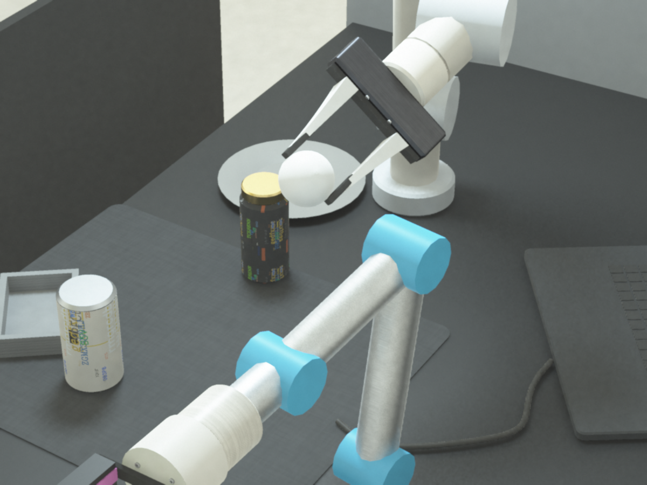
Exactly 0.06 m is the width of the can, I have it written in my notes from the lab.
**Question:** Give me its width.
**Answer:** 0.06 m.

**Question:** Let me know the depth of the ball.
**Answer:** 1.36 m.

